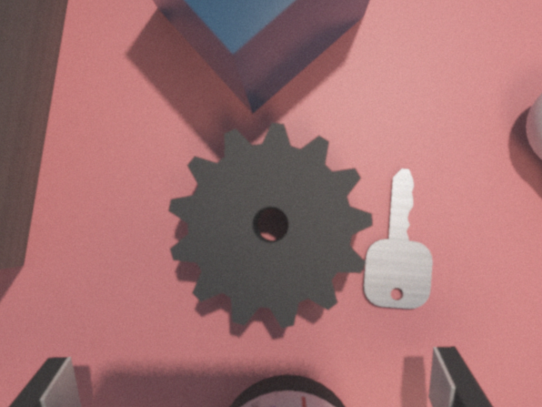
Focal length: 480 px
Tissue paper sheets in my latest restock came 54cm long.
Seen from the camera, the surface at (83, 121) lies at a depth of 15.7cm.
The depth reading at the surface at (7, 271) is 15.5cm.
